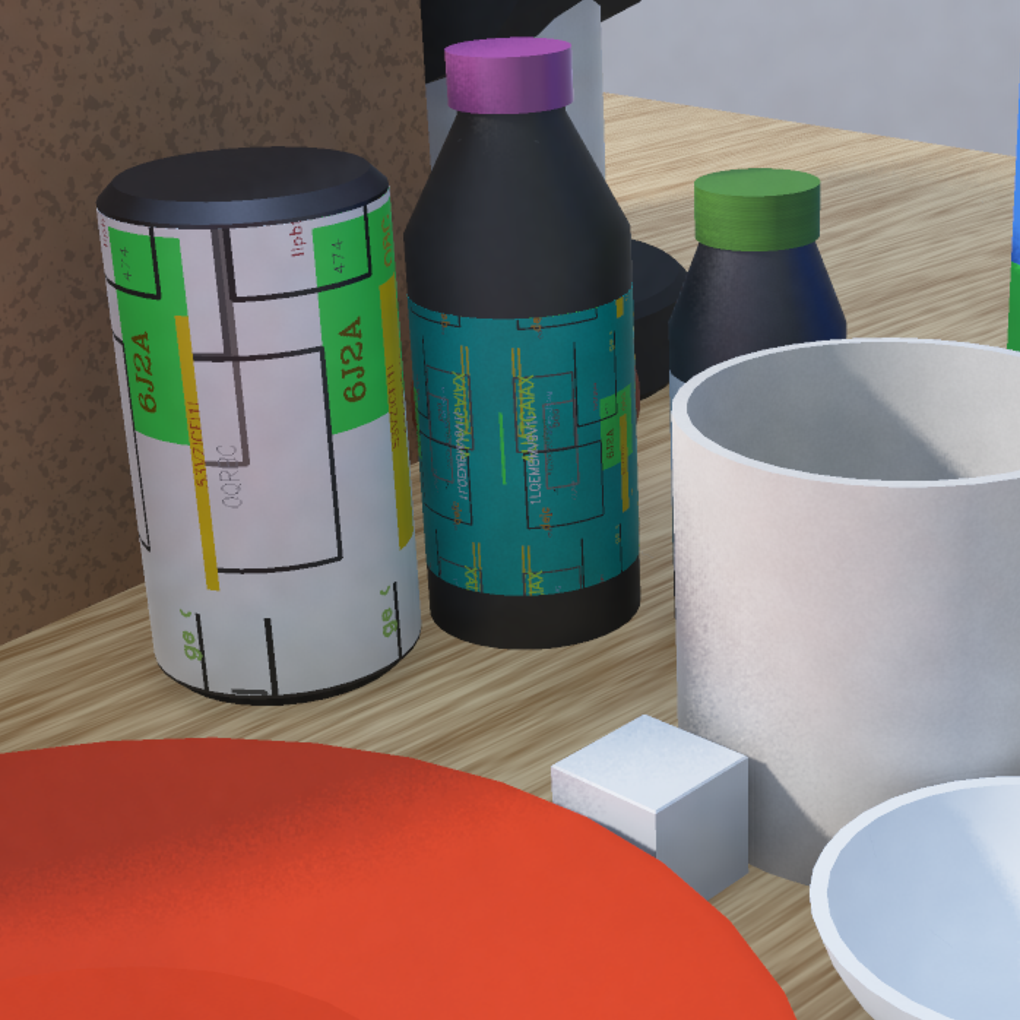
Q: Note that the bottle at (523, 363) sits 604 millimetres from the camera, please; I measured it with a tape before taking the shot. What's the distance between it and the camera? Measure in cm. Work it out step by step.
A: Distance from the camera: about 60.4 cm (as stated)
So the depth is 60.4 cm.
